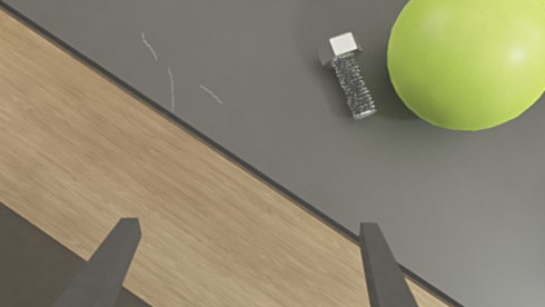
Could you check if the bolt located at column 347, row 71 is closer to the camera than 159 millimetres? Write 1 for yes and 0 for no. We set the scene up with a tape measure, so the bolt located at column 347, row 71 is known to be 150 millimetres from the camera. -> 1
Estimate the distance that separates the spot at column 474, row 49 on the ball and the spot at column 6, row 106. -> 1035 millimetres
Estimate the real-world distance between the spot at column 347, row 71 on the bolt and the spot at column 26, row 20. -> 124 millimetres
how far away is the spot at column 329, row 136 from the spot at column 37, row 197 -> 912 millimetres
